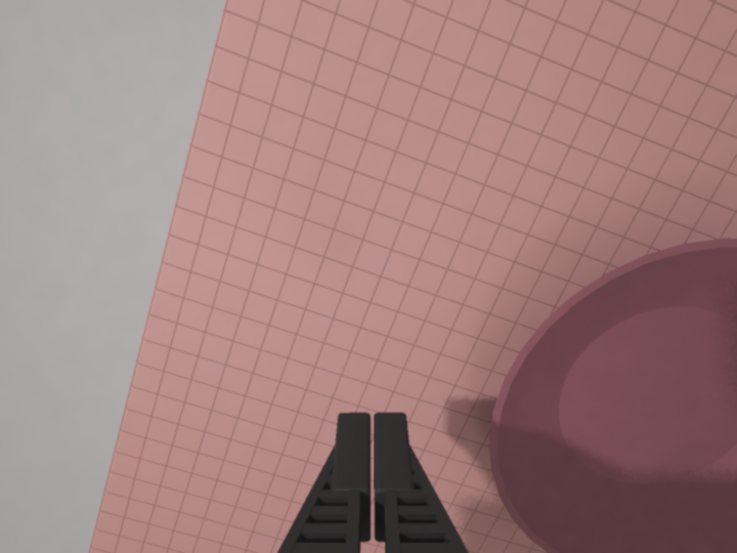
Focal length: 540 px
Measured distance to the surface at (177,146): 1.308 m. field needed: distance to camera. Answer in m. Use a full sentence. The z-distance from the camera to the surface at (177,146) is 1.308 m.
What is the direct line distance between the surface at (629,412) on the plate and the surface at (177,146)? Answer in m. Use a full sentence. The direct distance between the surface at (629,412) on the plate and the surface at (177,146) works out to 1.254 m.
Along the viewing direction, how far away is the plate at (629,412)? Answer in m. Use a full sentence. The camera is separated from the plate at (629,412) by 0.27 m.
